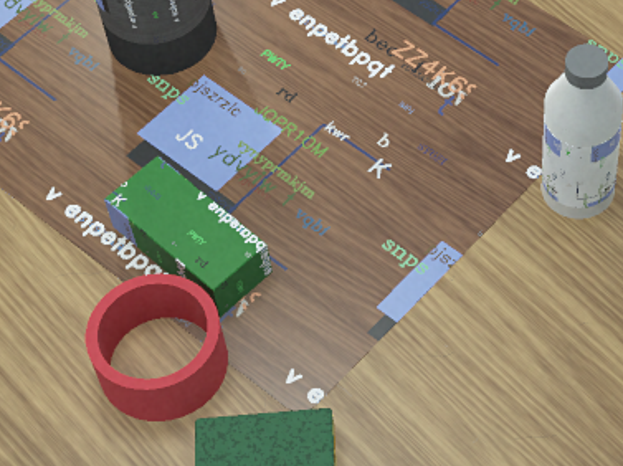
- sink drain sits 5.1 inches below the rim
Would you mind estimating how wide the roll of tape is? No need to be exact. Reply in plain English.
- The roll of tape has a width of 4 inches.
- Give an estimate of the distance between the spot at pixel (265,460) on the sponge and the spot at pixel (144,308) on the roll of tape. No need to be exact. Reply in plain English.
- Measured point to point, the spot at pixel (265,460) on the sponge and the spot at pixel (144,308) on the roll of tape are 6 inches apart.
